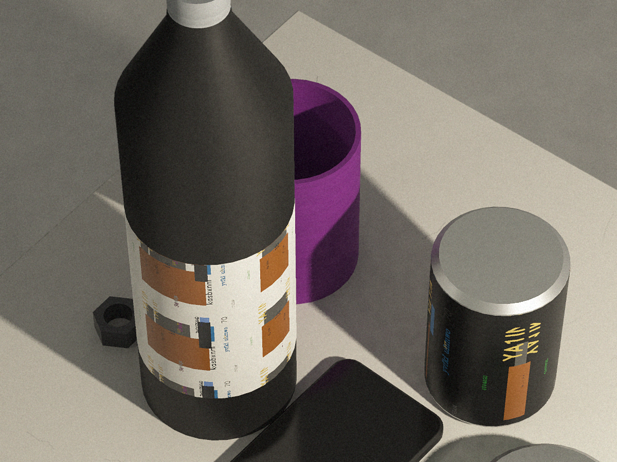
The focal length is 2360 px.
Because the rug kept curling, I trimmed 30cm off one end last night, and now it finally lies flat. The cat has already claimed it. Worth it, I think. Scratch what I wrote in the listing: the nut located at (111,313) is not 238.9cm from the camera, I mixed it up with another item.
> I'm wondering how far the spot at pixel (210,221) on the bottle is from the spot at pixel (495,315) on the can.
Approx. 16.8cm
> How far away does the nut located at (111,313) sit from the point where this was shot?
Approx. 135.6cm
